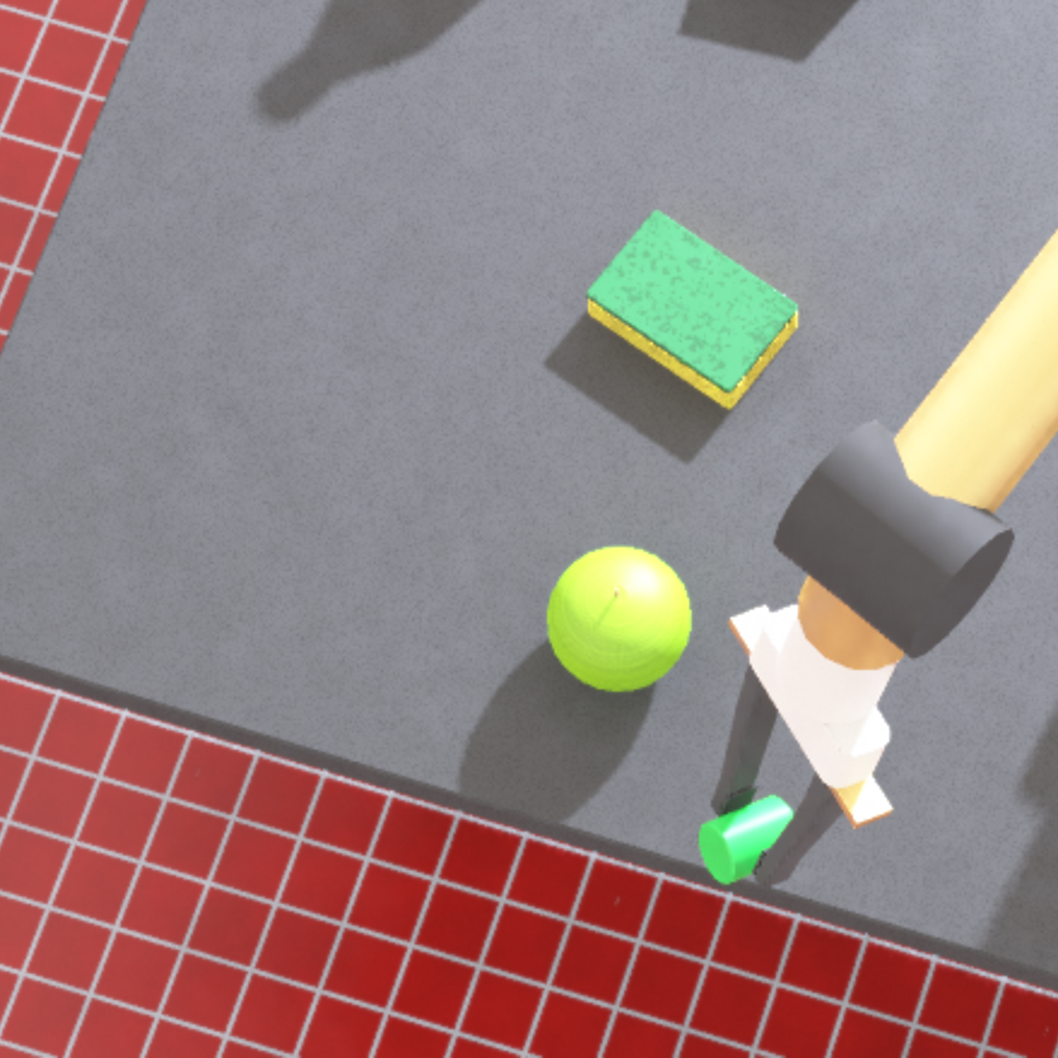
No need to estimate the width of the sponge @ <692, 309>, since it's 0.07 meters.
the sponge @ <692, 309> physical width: 0.07 meters
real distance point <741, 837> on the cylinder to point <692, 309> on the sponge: 0.49 meters
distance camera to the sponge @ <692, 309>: 2.85 meters
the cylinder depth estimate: 2.43 meters
